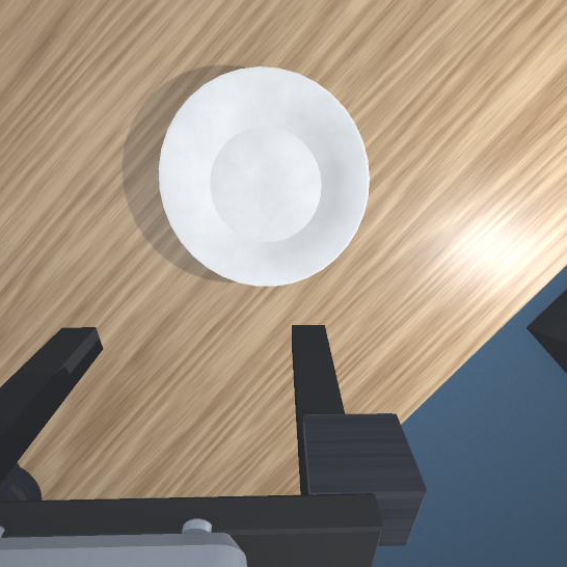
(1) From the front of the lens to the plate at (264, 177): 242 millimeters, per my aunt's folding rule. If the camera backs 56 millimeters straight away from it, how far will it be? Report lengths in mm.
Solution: 298 millimeters
